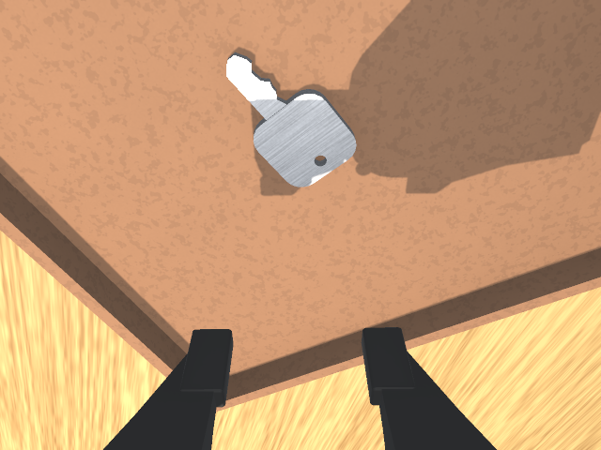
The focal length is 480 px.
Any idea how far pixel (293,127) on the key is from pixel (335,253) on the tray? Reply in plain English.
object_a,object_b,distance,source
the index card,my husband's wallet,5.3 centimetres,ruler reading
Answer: Straight-line distance, pixel (293,127) on the key to pixel (335,253) on the tray: 5.6 centimetres.
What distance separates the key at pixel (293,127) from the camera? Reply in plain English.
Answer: The camera sees the key at pixel (293,127) at a depth of 14.7 centimetres.
